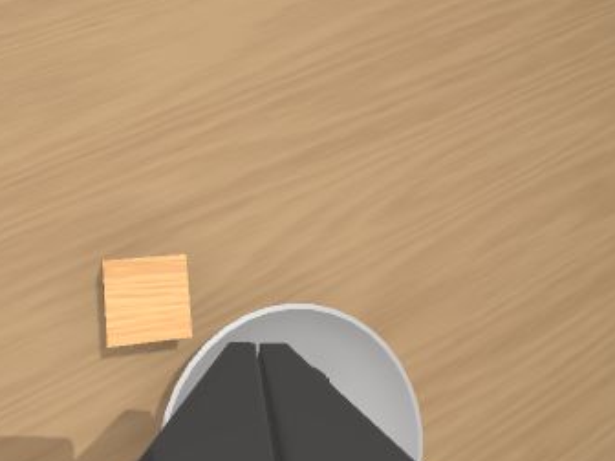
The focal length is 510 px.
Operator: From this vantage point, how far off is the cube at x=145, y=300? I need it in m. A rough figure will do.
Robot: Around 0.25m.
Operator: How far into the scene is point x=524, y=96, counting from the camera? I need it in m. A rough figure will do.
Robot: Maybe 0.42m.
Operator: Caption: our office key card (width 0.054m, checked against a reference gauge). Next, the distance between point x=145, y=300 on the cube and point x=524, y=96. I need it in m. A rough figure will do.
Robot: Straight line: 0.33m.
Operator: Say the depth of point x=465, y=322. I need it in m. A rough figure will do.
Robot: Estimated at 0.38m.
